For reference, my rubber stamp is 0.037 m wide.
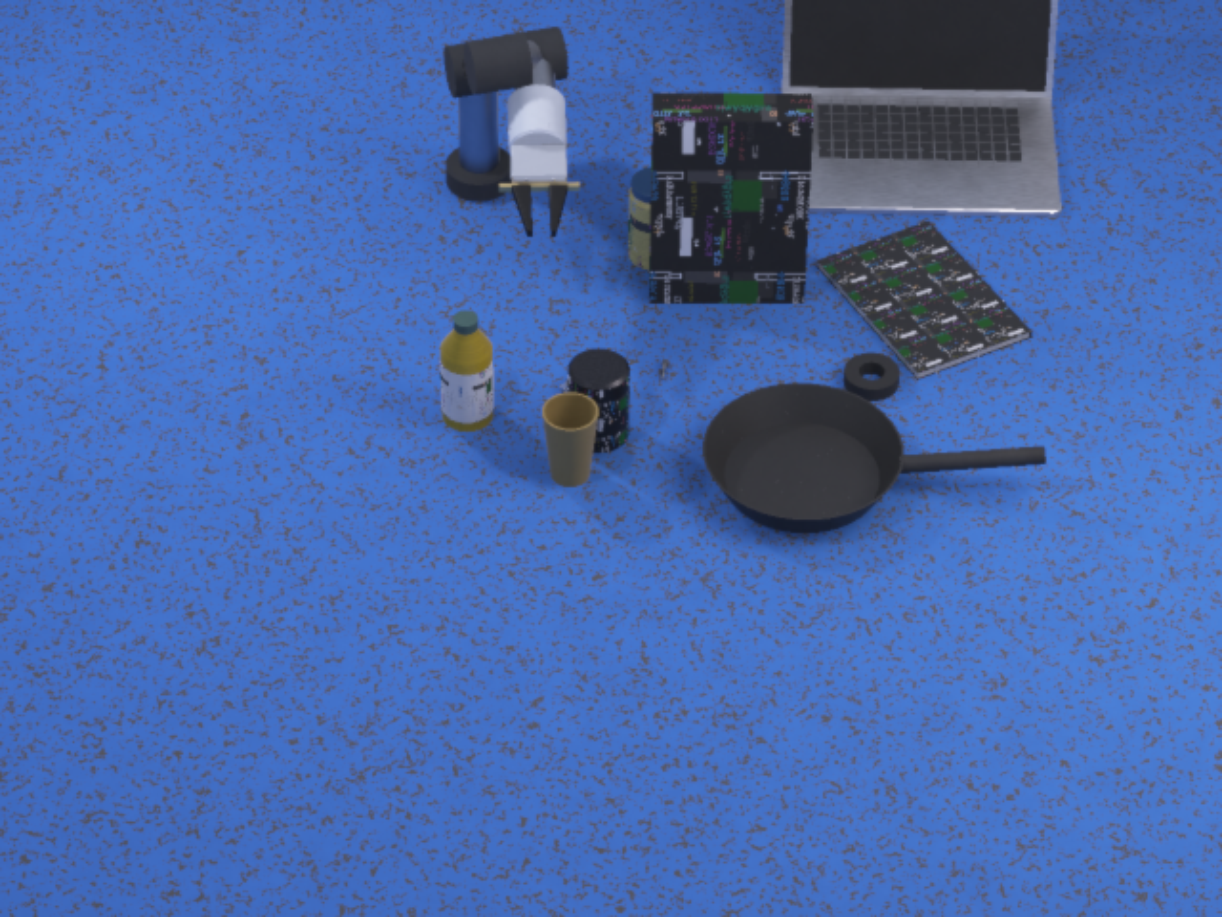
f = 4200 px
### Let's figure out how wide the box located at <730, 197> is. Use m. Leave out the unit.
0.19

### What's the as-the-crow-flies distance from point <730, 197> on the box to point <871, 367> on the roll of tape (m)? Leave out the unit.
0.27

